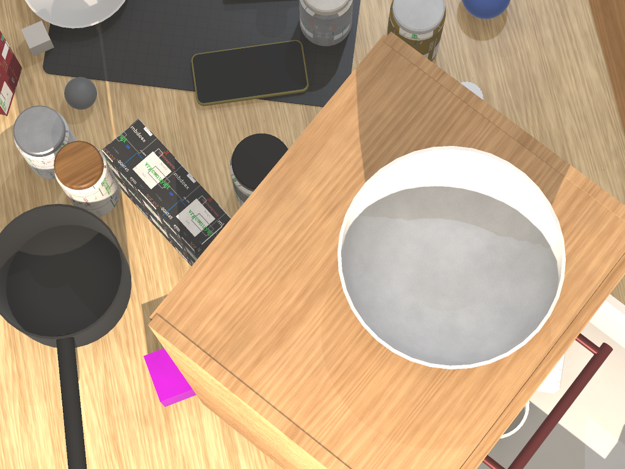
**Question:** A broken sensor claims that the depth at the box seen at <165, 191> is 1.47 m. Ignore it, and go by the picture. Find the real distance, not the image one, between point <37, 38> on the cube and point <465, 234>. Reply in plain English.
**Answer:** ~0.87 m

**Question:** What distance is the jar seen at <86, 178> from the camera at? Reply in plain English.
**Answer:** Depth: 1.78 m.

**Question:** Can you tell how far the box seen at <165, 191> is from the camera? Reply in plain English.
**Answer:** Roughly 1.73 m.

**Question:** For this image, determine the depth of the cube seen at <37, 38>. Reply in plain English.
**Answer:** 1.94 m.

